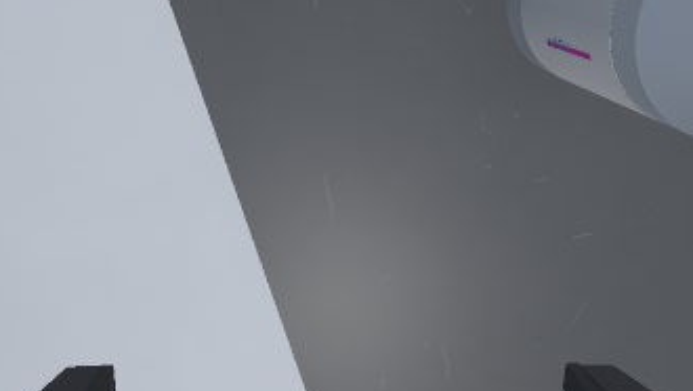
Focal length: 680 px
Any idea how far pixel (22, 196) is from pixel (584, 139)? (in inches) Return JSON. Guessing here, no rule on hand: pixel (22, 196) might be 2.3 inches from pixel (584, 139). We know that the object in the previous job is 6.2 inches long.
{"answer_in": 9.3}
